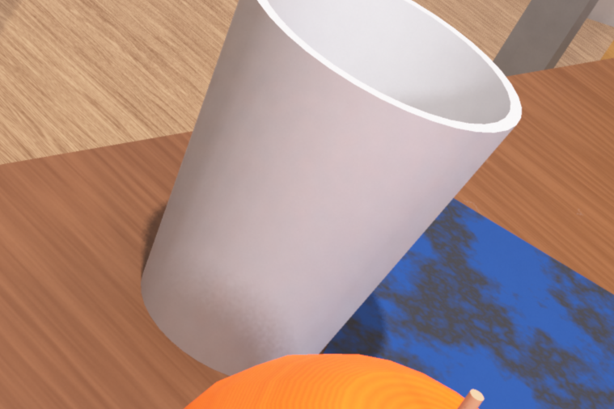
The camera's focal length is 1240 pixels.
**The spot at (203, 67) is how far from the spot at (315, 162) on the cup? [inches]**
Just about 94 inches.

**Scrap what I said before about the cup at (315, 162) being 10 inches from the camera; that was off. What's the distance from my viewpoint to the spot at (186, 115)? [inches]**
Around 95.4 inches.

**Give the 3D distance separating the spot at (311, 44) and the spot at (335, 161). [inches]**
My estimate is 2.5 inches.

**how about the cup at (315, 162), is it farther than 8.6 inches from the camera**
yes

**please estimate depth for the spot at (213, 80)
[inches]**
I'd say 11.7 inches.

